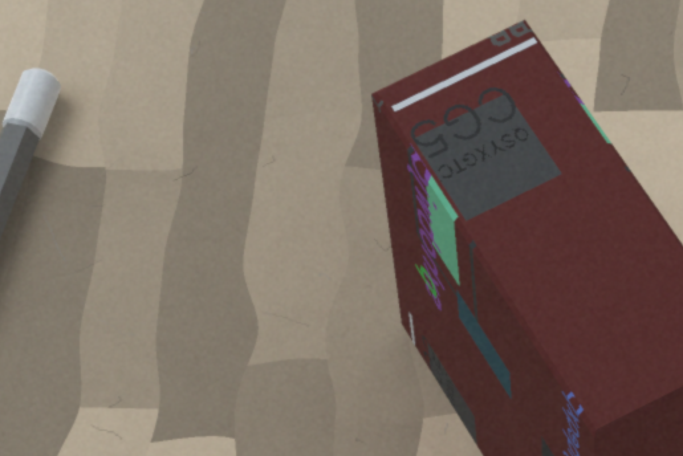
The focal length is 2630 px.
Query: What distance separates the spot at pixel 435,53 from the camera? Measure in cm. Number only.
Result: 53.3
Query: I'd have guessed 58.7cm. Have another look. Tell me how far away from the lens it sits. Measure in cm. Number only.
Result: 53.3
